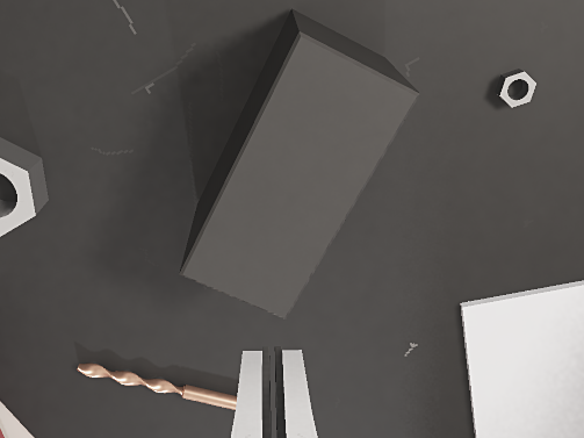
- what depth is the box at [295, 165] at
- 6.1 inches from the camera.
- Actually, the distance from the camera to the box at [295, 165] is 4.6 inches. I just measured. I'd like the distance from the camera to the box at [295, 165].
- 4.6 inches, as you mentioned.
